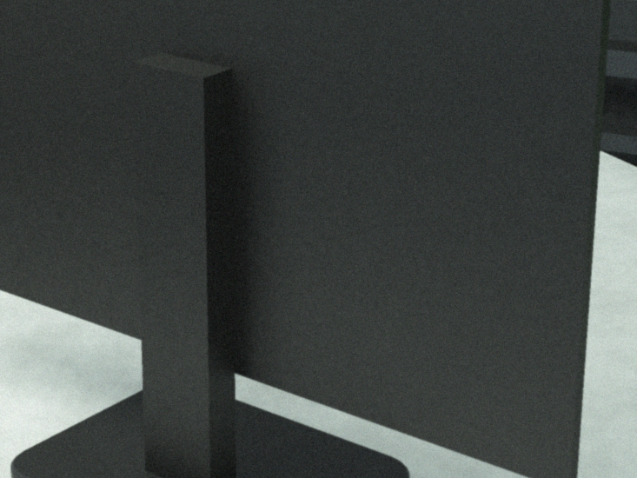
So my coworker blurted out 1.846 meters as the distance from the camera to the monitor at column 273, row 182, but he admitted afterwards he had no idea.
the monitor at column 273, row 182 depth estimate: 0.997 meters.
